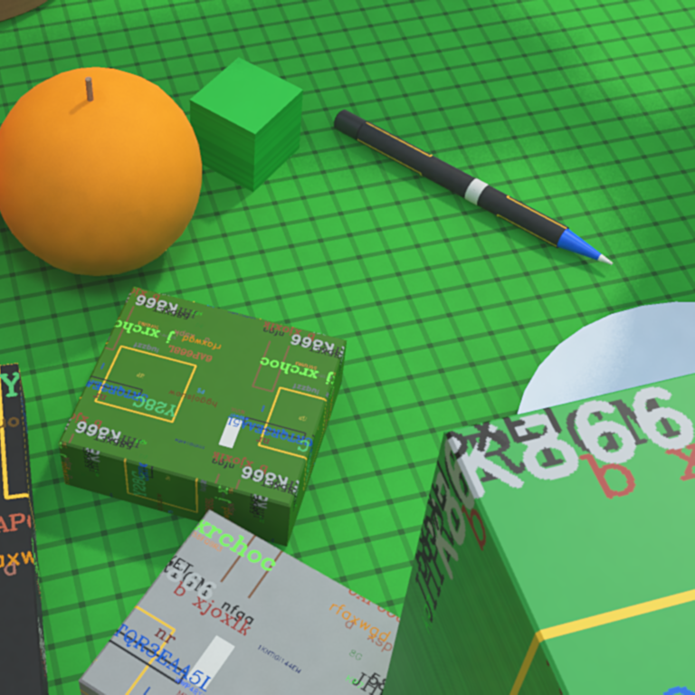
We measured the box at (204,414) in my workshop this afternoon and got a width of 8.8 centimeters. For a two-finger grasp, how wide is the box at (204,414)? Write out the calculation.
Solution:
Actual size = 8.8 cm (as stated)
So the width is 8.8 cm.
